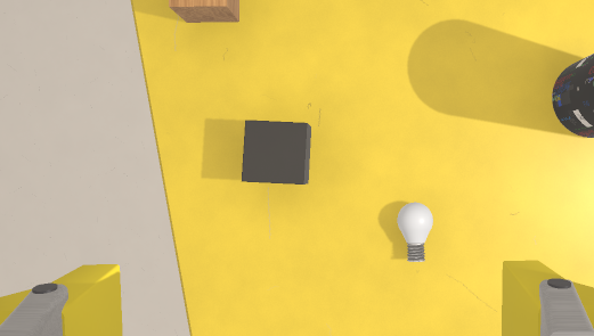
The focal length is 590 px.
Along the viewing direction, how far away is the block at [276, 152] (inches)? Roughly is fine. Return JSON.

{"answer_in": 14}

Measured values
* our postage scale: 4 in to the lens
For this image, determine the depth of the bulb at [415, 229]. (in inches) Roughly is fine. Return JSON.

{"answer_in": 15}

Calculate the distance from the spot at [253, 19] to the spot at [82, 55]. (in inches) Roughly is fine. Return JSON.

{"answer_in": 30}

